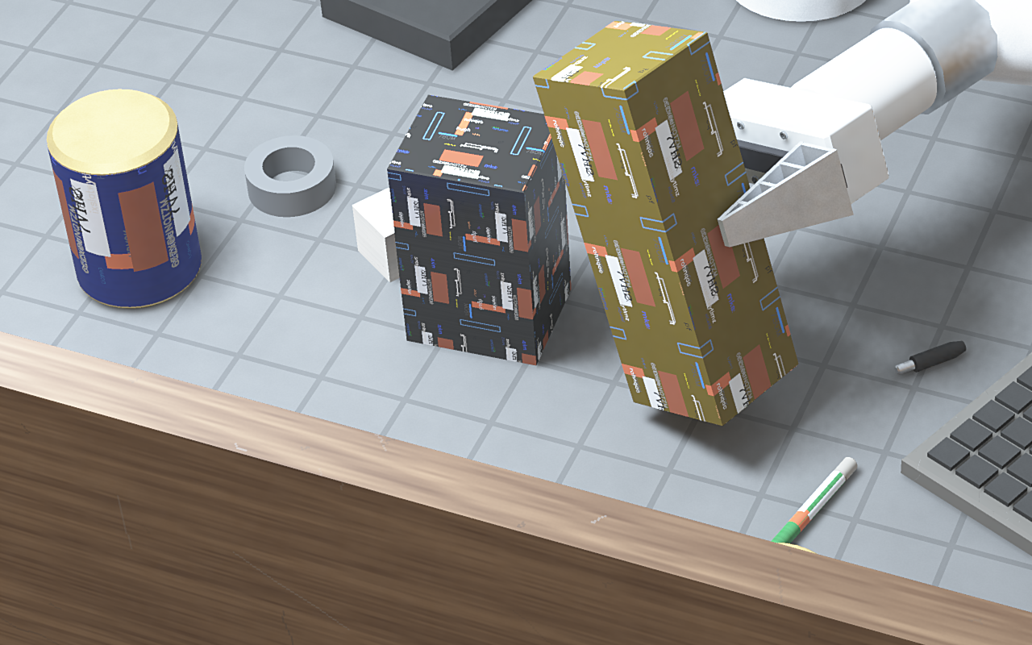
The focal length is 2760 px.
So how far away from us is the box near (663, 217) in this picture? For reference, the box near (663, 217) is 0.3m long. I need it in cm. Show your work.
True span ≈ 30.0 cm (given)
Endpoints: (610, 24), (732, 417)
Span in pixels = √((732 - 610)² + (417 - 24)²) = 412 px
Depth = focal length · true span / span in pixels = 2760 · 30.0 / 412 = 201.0 cm
